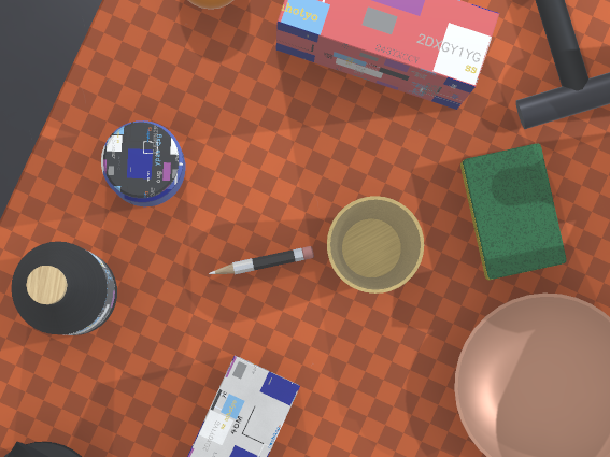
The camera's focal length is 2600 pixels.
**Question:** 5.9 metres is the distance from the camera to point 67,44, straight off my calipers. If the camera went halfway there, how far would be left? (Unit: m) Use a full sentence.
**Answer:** That would be 2.95 metres.

